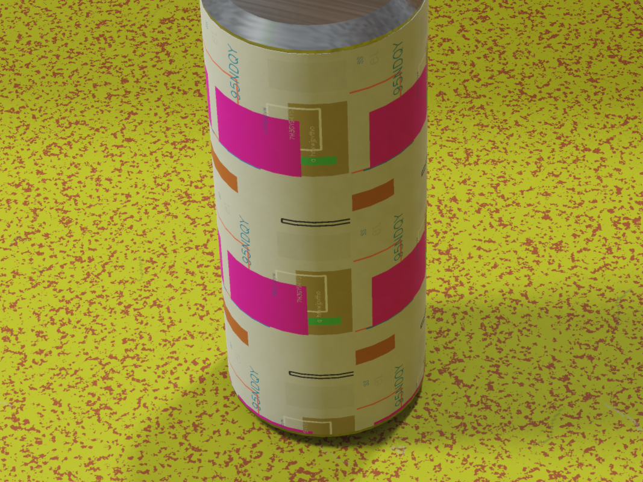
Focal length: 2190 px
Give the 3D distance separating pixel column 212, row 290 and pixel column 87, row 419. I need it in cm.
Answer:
5.8 cm
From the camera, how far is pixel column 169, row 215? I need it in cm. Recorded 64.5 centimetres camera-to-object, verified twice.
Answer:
64.5 cm
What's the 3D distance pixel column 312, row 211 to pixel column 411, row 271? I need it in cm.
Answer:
4.1 cm
